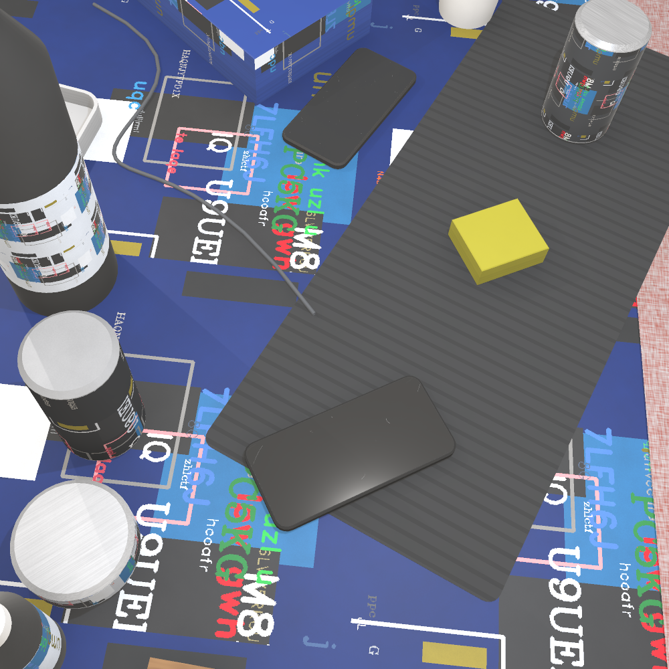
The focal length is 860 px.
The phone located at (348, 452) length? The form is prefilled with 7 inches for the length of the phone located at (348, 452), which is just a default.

6 inches.

